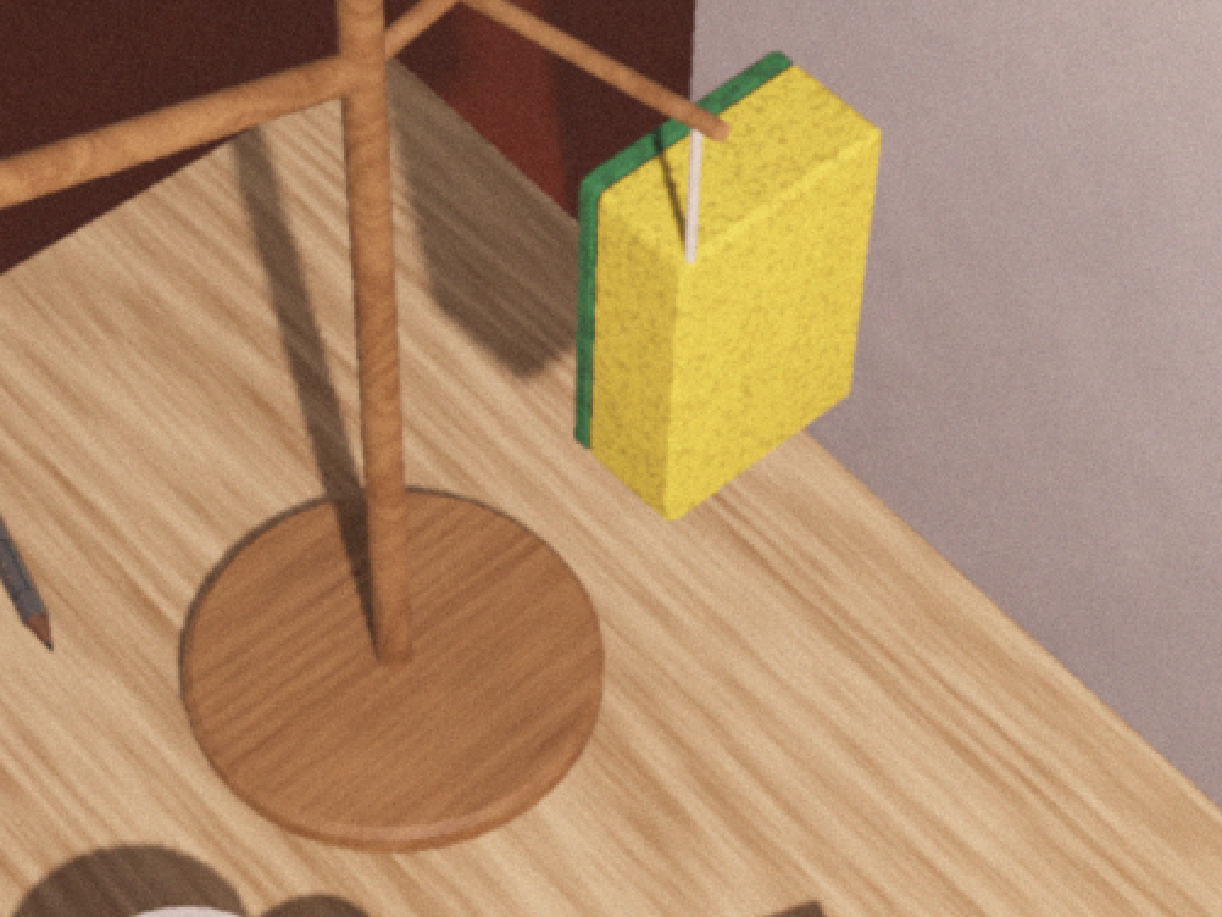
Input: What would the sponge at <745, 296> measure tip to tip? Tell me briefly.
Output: Around 12.1 centimeters, longest side.
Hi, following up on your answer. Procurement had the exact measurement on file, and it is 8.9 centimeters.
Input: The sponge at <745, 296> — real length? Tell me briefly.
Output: No need to estimate: it's 8.9 centimeters.
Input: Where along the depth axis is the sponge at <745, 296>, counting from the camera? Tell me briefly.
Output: 66 centimeters from the camera.
